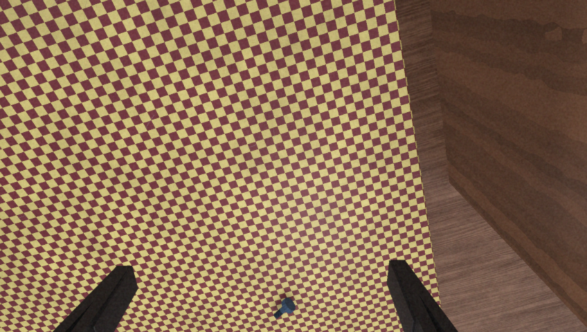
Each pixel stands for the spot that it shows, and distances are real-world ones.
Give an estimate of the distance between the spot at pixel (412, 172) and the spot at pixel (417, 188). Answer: The vector from the spot at pixel (412, 172) to the spot at pixel (417, 188) has a length of 0.023 m.
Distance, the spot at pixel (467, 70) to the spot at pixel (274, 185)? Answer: Between the spot at pixel (467, 70) and the spot at pixel (274, 185), the distance is 0.693 m.
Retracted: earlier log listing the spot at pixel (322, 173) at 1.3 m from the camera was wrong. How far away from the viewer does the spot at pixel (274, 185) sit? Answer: The distance from the camera to the spot at pixel (274, 185) is 0.382 m.
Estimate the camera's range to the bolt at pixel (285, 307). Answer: The scene depth at the bolt at pixel (285, 307) is 0.443 m.
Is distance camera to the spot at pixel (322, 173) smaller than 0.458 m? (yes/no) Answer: Yes
